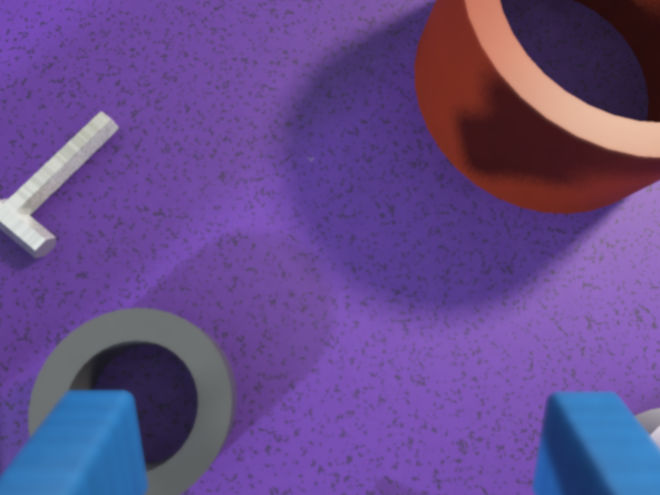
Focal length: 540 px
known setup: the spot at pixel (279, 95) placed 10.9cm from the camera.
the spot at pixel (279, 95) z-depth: 10.9cm
